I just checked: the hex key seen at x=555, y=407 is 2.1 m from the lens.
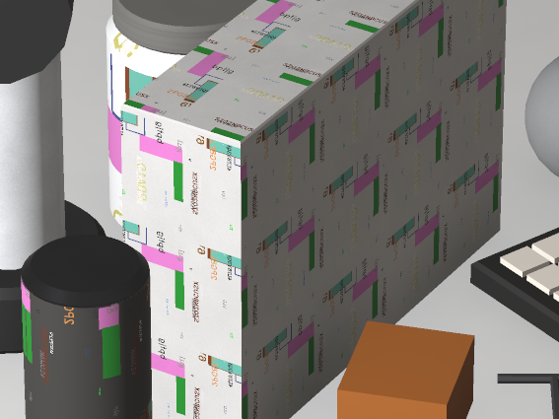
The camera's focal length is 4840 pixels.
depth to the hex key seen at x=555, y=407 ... 2.1 m
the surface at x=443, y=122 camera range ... 2.1 m
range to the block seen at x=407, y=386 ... 2.1 m
